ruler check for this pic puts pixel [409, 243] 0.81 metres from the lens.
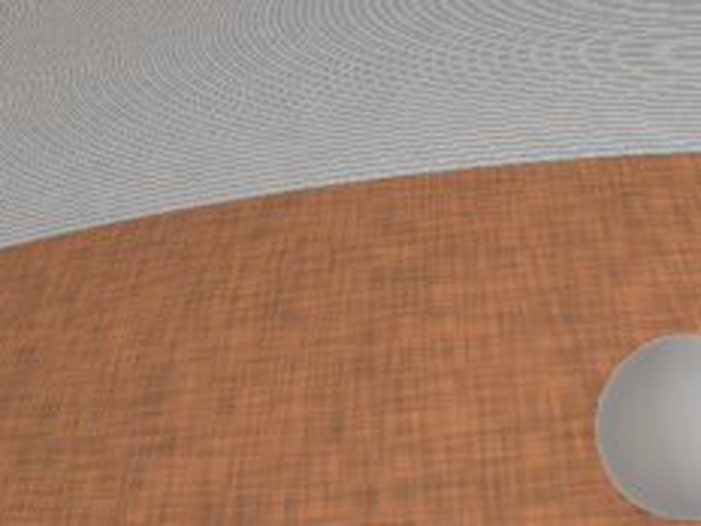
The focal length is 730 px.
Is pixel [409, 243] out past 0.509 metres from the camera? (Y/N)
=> Y
